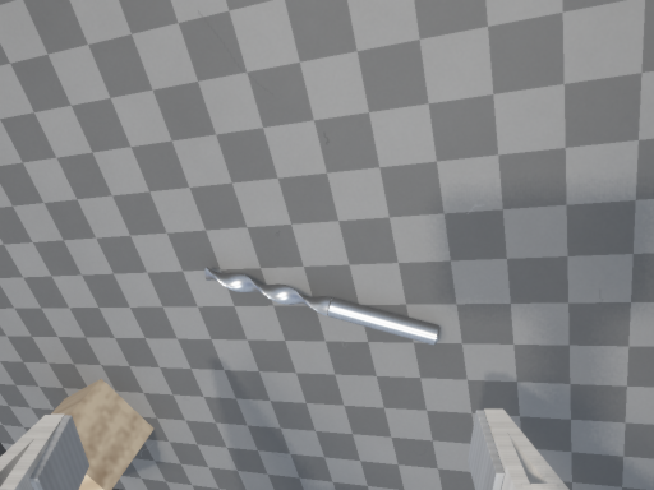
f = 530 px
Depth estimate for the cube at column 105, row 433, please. around 8.2 in
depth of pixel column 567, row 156 around 4.7 in
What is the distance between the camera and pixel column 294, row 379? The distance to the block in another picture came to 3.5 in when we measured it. around 7.2 in
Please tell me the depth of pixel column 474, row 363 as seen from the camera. around 6.2 in
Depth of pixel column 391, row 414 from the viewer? around 7 in
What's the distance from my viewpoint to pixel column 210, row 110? around 5.5 in
